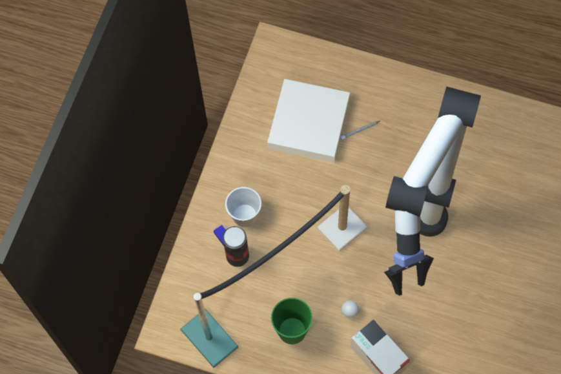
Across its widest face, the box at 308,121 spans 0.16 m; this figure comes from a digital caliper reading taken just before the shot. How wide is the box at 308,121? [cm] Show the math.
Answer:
True size ≈ 16.0 cm (your figure)
Answer: 16.0 cm
